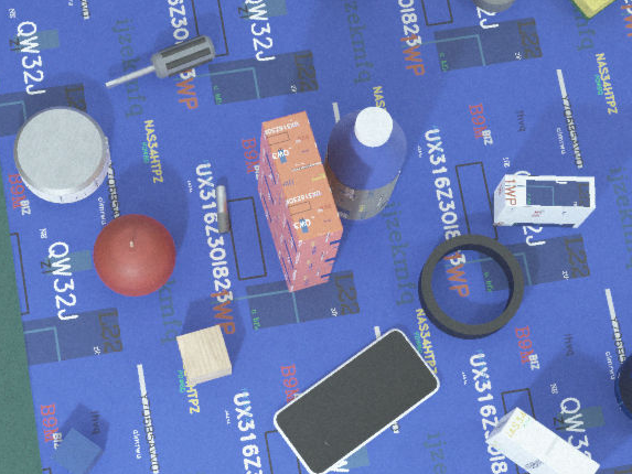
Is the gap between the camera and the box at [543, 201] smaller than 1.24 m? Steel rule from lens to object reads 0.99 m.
yes

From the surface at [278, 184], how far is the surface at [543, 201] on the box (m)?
0.2 m

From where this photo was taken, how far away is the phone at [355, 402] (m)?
0.99 m

